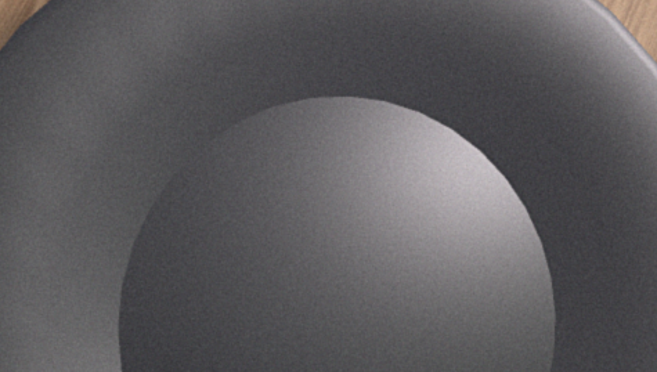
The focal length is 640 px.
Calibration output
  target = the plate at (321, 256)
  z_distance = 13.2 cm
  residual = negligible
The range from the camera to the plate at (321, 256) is 13.2 cm.
